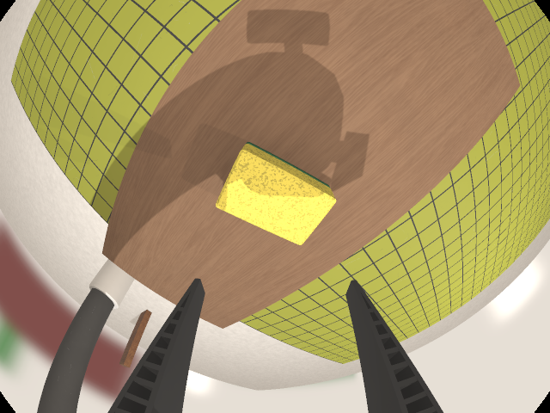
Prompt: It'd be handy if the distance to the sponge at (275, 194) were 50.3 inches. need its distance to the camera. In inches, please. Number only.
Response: 6.8

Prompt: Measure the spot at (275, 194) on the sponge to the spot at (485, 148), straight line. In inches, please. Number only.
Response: 11.2

